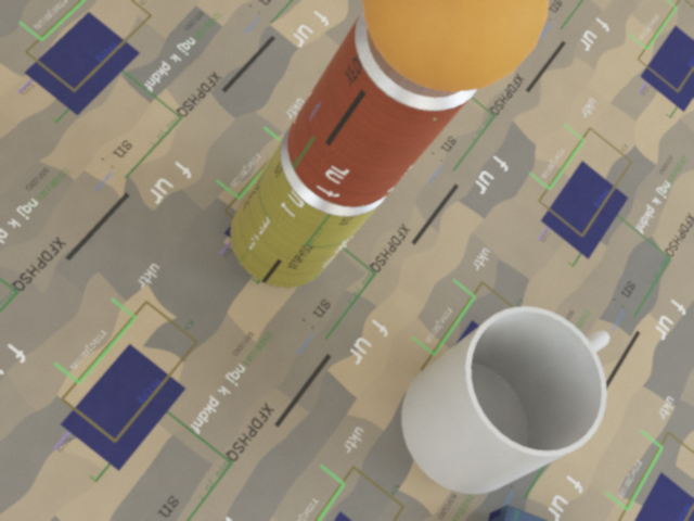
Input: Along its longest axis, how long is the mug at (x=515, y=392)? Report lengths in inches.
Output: Somewhere around 5.2 inches.
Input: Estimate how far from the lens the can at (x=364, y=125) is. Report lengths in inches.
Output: Looks like 24.9 inches.
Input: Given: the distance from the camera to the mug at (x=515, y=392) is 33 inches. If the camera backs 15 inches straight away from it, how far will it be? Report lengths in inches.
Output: Going by the figure you gave, it's 48 inches.
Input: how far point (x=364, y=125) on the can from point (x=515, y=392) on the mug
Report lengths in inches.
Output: 10.8 inches
